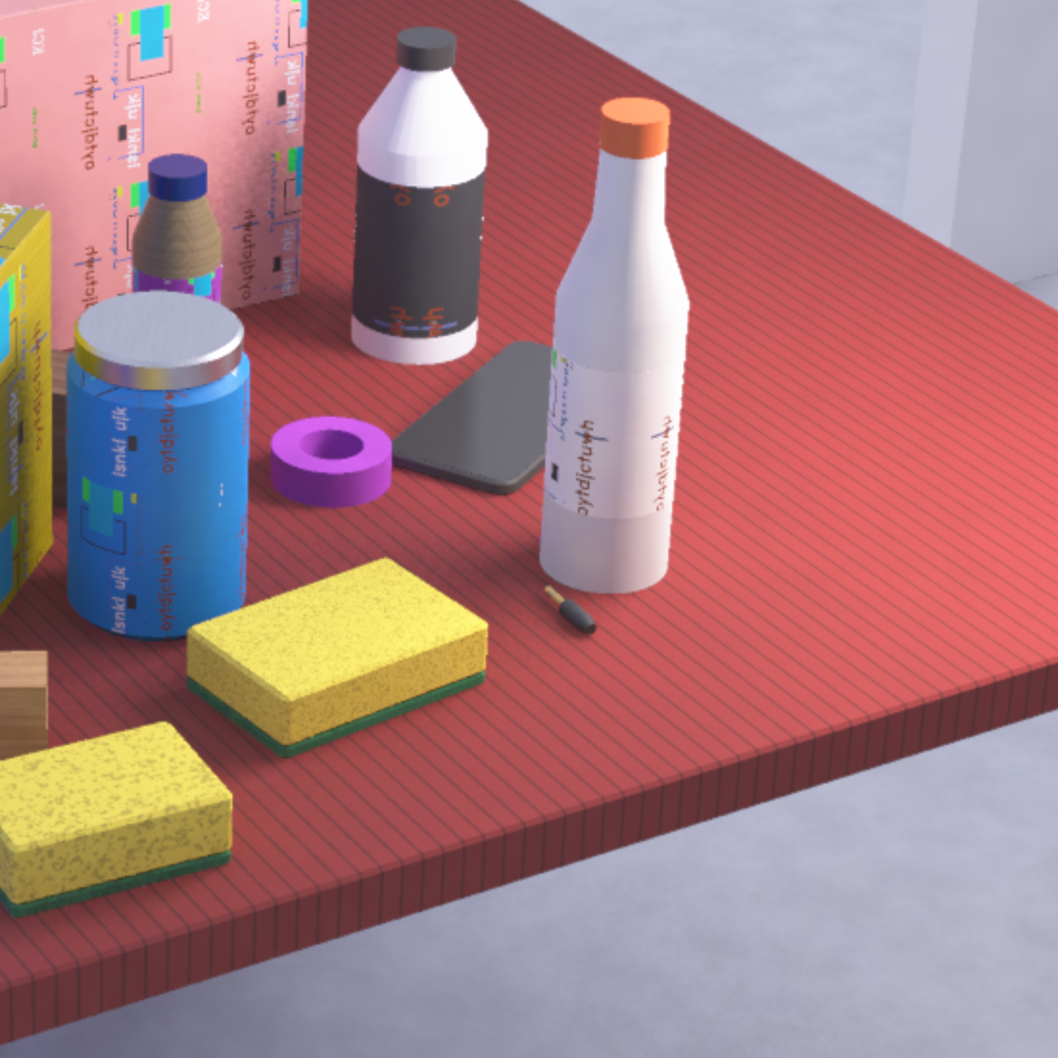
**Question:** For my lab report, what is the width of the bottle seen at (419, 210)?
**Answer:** The true width of the bottle seen at (419, 210) is 0.07 meters.

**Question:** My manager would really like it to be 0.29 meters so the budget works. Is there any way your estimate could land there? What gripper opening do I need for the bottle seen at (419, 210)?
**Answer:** The width of the bottle seen at (419, 210) is 0.07 meters.

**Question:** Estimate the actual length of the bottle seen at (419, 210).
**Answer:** Along its longest axis, the bottle seen at (419, 210) measures 0.18 meters.

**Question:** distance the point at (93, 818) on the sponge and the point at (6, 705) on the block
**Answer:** Measured point to point, the point at (93, 818) on the sponge and the point at (6, 705) on the block are 0.09 meters apart.

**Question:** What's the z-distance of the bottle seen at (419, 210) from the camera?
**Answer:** Seen from the camera, the bottle seen at (419, 210) lies at a depth of 1.92 meters.

